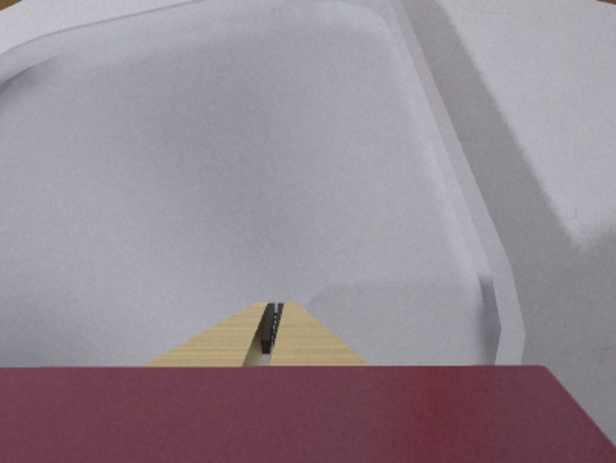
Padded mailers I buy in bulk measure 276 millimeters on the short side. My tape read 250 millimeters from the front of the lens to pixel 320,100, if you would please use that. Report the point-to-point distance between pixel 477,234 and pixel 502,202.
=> ~44 millimeters
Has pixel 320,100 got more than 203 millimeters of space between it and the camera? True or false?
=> True
